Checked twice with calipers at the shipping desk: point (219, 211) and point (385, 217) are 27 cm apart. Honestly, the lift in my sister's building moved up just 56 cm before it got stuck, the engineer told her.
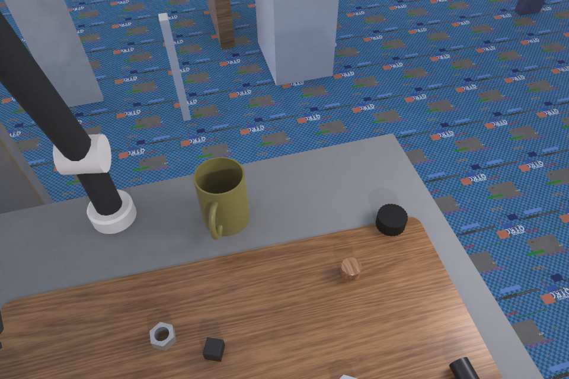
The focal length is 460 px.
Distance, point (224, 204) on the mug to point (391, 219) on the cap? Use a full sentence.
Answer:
Measured in 3D, the distance from point (224, 204) on the mug to point (391, 219) on the cap is 27 cm.
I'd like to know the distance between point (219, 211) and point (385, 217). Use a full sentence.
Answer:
A straight line from point (219, 211) to point (385, 217) would be 27 cm long.
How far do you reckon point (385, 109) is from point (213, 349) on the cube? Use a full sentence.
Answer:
Taking depth into account, point (213, 349) on the cube and point (385, 109) are 192 cm apart.
